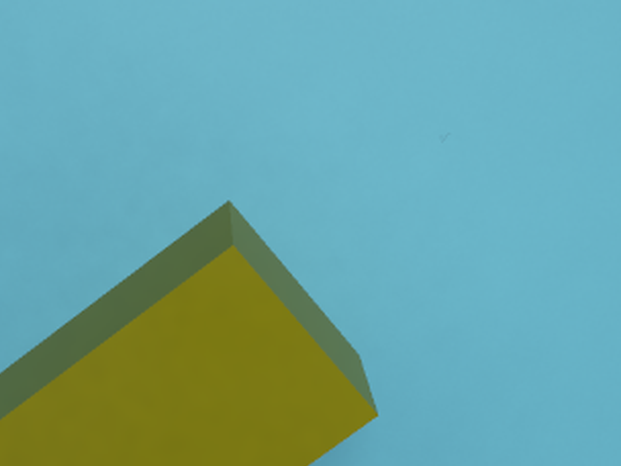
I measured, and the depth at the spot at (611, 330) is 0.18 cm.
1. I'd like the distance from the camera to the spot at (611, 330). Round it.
About 0.18 m, going by the photo. Is 0.18 cm a typo?
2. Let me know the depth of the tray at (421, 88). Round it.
0.16 m
